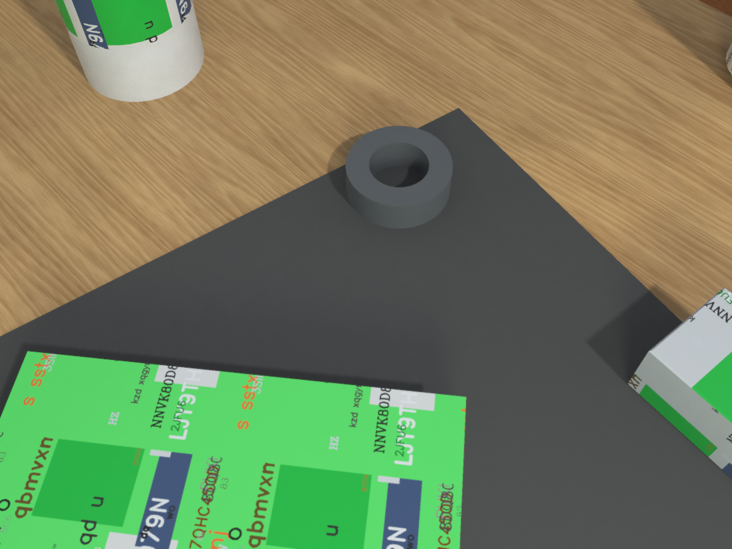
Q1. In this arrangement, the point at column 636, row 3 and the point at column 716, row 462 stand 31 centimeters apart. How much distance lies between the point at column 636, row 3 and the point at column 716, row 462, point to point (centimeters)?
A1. 31 centimeters.

